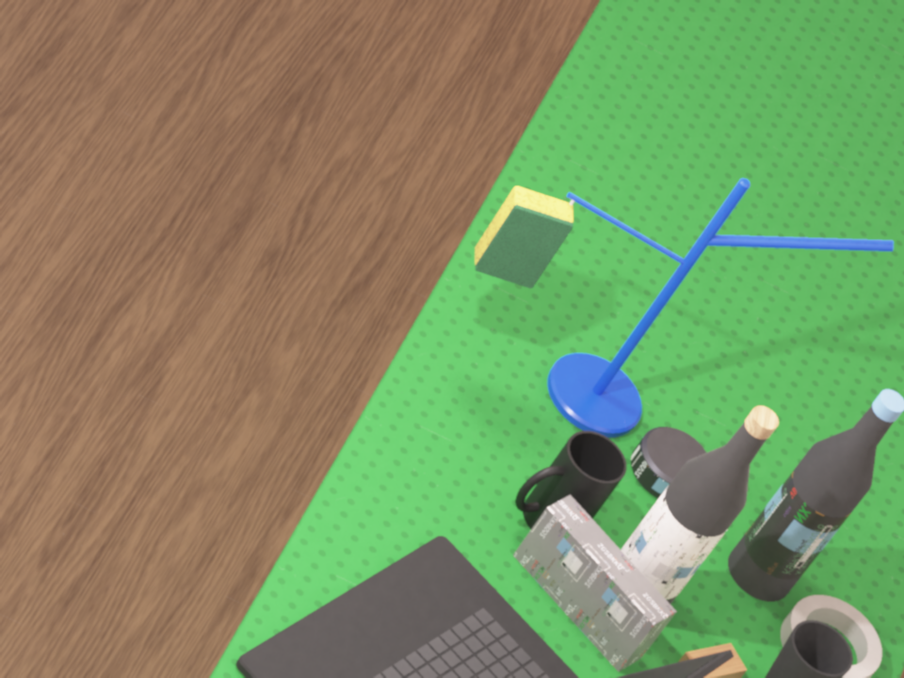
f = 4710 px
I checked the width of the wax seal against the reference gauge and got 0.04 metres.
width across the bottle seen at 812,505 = 0.08 metres
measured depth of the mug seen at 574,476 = 4.89 metres
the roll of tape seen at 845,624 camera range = 5.07 metres
